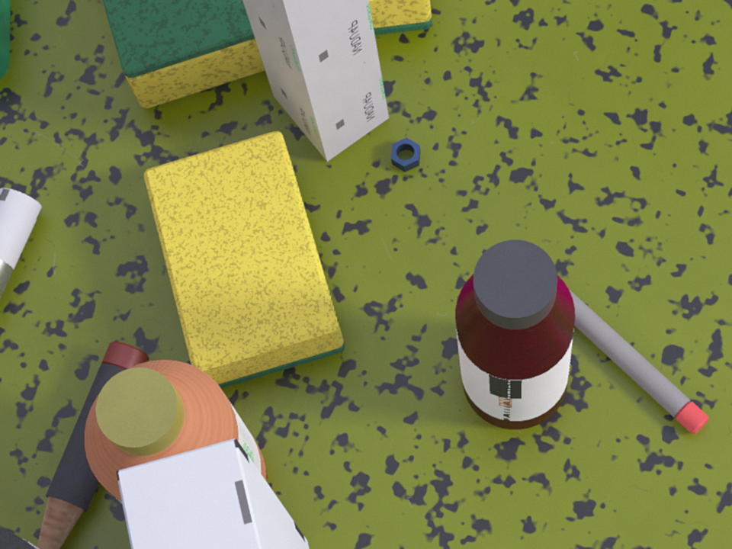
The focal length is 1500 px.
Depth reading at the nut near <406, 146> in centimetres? 69.4 centimetres
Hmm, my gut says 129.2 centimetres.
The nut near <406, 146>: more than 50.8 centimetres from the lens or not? yes
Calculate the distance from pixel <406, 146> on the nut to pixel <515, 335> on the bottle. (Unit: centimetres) 17.1 centimetres
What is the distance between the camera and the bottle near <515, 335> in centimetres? 54.9 centimetres
